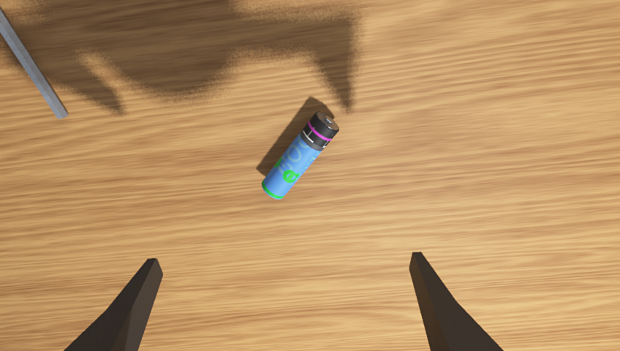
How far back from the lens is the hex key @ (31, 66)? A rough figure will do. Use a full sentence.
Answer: In camera coordinates, the hex key @ (31, 66) has a depth of 6 inches.
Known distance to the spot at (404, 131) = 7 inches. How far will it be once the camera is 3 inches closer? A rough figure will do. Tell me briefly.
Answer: That would be 4 inches.
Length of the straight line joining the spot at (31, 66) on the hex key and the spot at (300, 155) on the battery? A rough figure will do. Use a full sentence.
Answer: Taking depth into account, the spot at (31, 66) on the hex key and the spot at (300, 155) on the battery are 5 inches apart.
